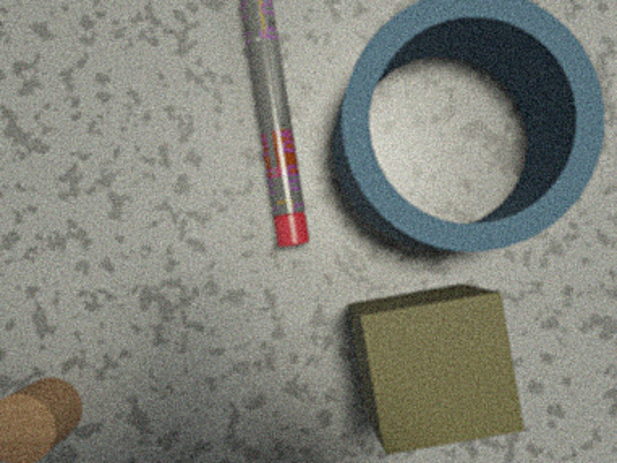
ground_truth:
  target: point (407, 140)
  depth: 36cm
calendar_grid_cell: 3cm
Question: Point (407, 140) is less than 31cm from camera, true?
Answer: no

